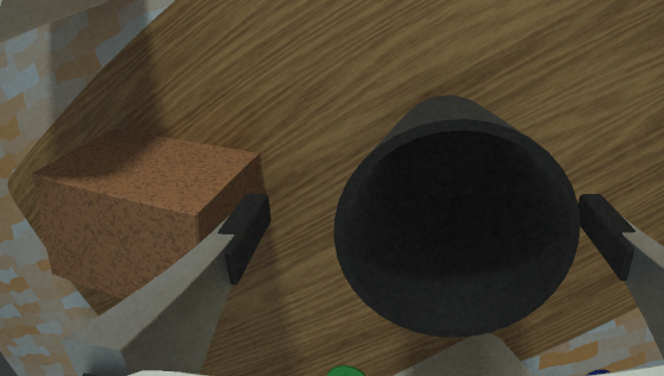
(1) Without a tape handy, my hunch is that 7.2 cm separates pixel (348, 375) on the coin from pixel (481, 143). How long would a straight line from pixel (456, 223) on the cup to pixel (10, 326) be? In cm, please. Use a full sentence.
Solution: The 3D distance between pixel (456, 223) on the cup and pixel (10, 326) comes to 39.6 cm.
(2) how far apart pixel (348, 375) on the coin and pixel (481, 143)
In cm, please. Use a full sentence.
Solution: The 3D distance between pixel (348, 375) on the coin and pixel (481, 143) comes to 16.3 cm.
